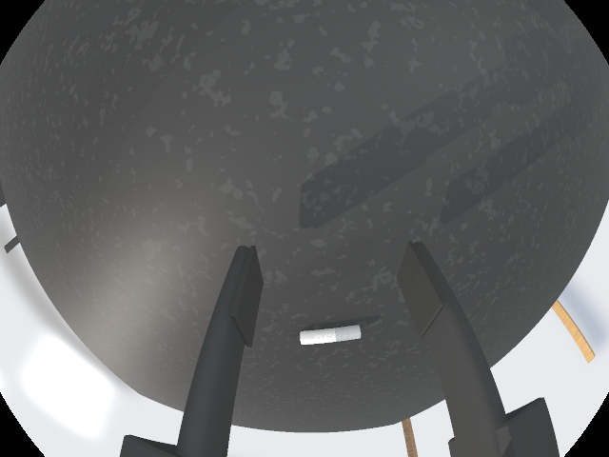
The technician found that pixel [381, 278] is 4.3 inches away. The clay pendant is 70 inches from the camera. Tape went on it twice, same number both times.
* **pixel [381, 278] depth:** 4.3 inches.
